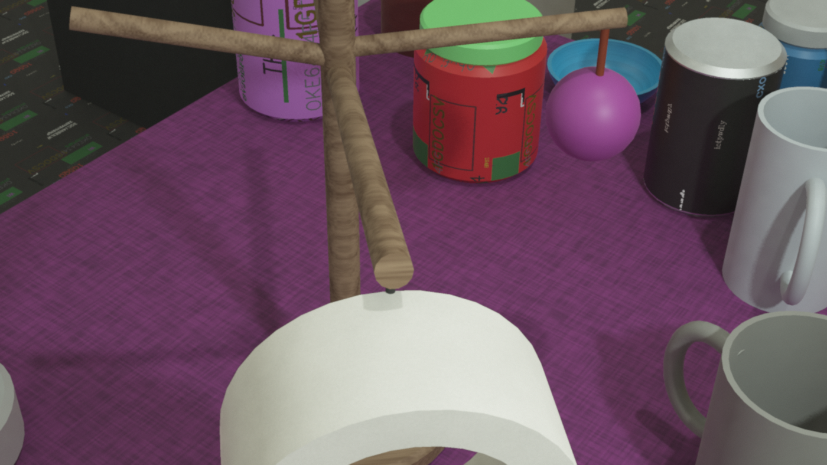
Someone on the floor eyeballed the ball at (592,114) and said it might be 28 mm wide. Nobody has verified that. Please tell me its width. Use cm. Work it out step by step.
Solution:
Depth ≈ 52.2 cm
Endpoints: (559, 147), (626, 80)
Size in the image = sqrt((626 - 559)^2 + (147 - 80)^2) = 95 px
Focal length ≈ 1170 px
True size = depth * size in the image / focal length = 52.2 * 95 / 1170 = 4.2 cm
